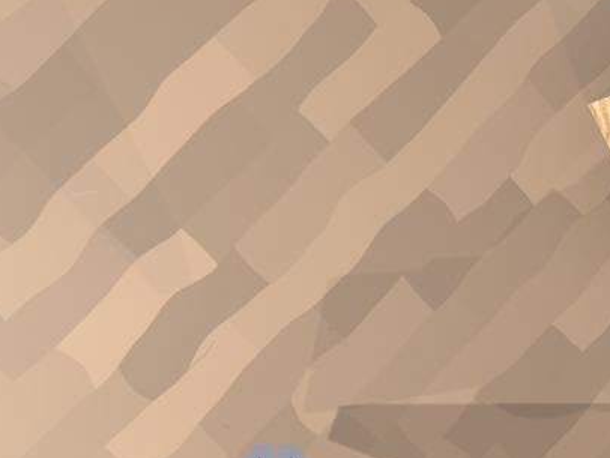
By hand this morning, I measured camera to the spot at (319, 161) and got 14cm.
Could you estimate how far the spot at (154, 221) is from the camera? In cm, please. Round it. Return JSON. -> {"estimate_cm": 13}
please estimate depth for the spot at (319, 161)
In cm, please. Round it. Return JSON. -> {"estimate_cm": 14}
